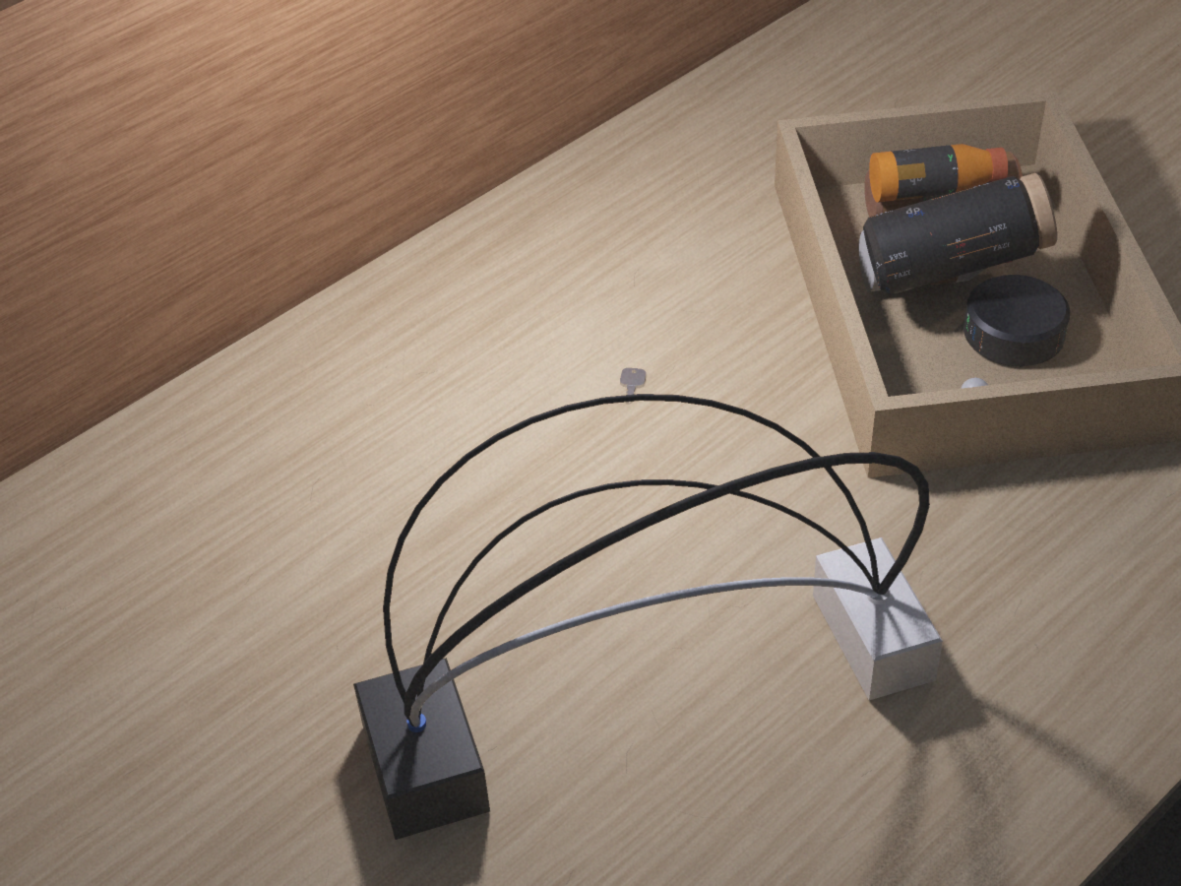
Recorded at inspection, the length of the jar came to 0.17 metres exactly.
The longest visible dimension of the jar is 0.17 metres.
